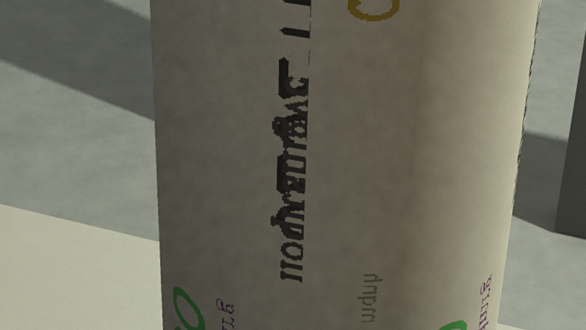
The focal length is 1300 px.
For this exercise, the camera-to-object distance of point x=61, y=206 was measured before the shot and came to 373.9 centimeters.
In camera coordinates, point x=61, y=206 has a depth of 373.9 centimeters.
